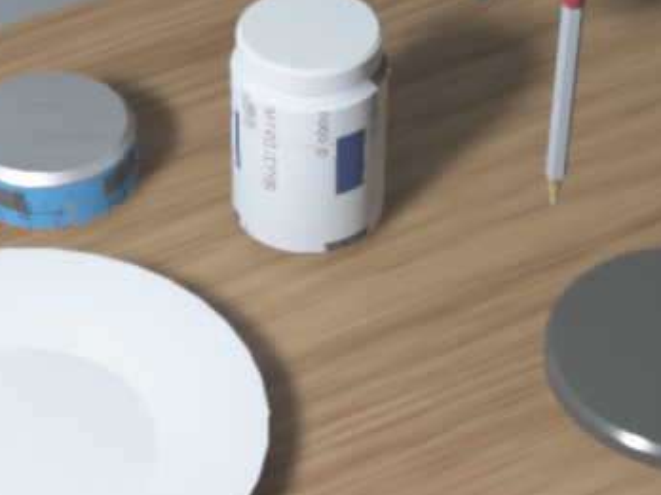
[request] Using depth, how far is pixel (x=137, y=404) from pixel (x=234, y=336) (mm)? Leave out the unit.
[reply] 52
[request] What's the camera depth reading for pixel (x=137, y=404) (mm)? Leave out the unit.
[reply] 1030
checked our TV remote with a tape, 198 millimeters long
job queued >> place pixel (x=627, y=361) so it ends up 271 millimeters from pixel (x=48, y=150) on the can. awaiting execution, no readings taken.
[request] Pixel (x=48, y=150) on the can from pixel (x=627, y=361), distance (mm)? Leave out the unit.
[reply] 286
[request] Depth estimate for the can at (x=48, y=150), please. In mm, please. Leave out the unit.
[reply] 1108
